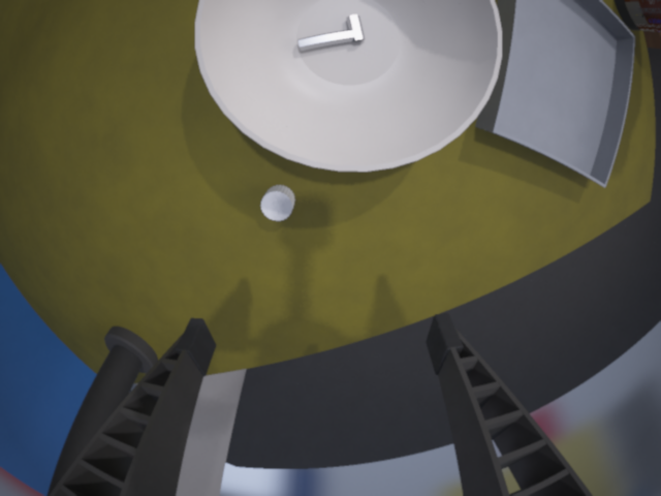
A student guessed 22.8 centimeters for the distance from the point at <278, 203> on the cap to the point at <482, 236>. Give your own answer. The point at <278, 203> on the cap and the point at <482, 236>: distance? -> around 17.3 centimeters
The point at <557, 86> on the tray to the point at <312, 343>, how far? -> around 34.3 centimeters
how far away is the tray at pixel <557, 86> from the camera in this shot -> around 13.1 centimeters
